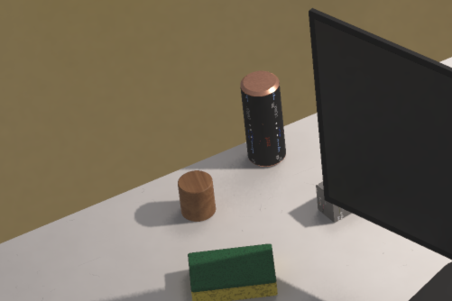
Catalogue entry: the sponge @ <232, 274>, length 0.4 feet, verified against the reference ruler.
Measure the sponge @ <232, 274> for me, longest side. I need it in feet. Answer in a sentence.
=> It's 0.4 feet, as stated.
